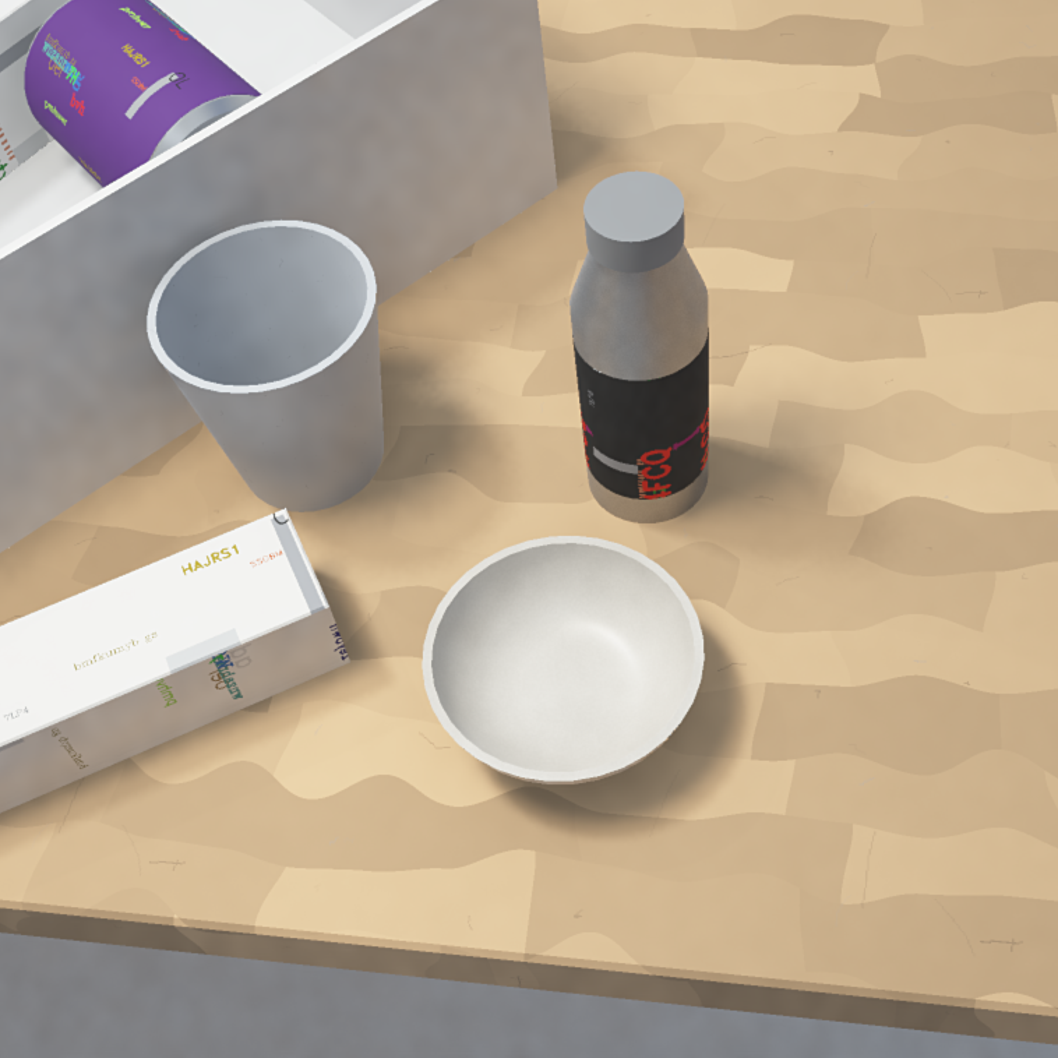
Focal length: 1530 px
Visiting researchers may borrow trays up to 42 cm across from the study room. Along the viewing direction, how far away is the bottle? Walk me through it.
Actual span ≈ 4.3 cm
Endpoints: (574, 347), (708, 347)
Apparent span = 708 − 574 = 134 px
Distance = focal length × actual span ÷ apparent span = 1530 × 4.3 ÷ 134 = 49.1 cm
